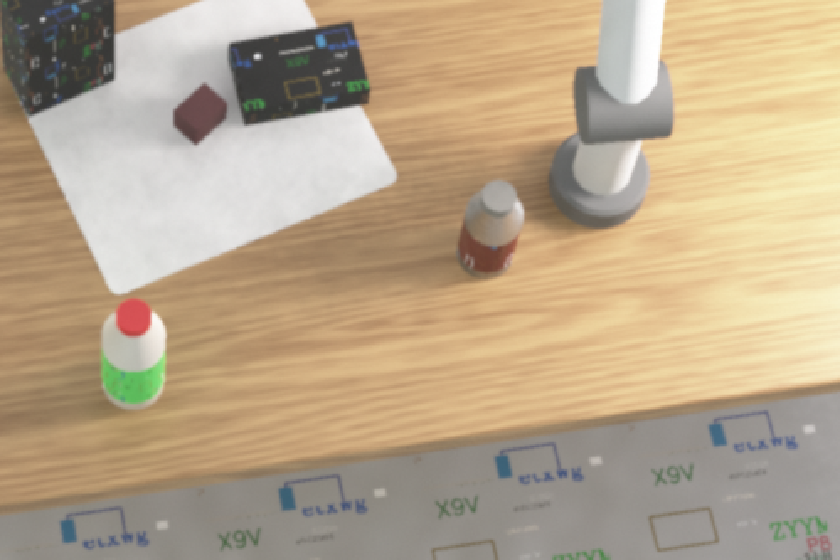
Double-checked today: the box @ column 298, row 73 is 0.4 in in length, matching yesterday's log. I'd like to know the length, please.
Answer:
I think there's been a mix-up: it looks like 0.4 ft, not 0.4 in.
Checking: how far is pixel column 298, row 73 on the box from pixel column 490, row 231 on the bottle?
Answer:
0.8 ft.
